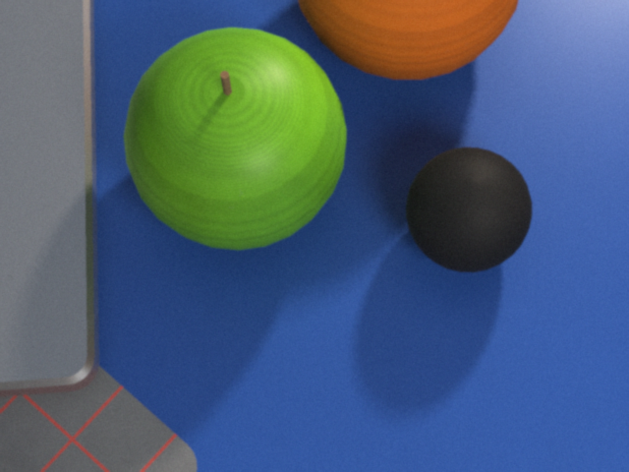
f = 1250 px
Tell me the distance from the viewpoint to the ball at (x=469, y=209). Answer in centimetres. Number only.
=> 37.8
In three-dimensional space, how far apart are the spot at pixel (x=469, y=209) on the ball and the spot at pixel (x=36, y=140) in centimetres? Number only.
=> 14.7
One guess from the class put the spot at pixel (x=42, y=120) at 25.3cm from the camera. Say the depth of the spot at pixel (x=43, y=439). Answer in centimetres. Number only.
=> 39.3
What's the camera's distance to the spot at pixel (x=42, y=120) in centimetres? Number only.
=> 42
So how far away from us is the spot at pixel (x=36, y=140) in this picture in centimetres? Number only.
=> 41.7
